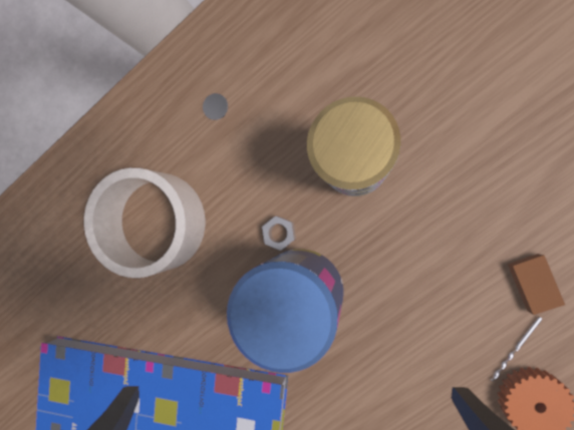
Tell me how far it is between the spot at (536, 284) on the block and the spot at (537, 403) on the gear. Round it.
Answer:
10 centimeters
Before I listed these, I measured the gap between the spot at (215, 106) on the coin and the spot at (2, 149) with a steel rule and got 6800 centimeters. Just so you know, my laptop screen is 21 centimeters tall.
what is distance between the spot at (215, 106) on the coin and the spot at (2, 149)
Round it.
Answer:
I think there's been a mix-up: it looks like 108 centimeters, not 6800 centimeters.
